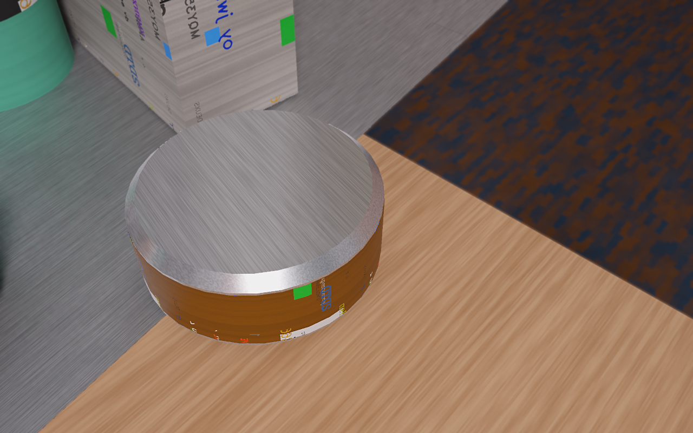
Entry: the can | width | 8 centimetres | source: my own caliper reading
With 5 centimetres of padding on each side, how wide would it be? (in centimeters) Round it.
18
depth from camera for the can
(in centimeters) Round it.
20
